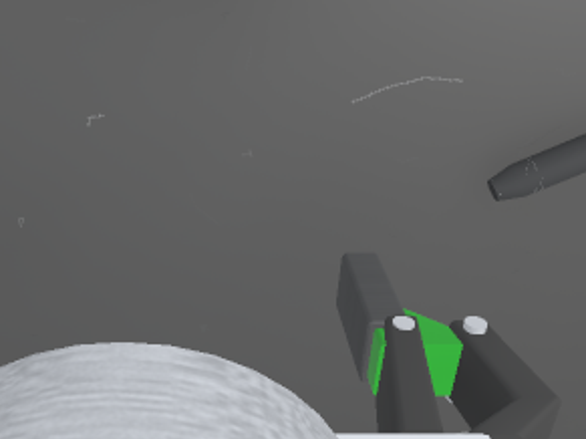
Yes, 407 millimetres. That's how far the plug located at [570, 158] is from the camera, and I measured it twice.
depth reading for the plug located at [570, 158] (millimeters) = 407
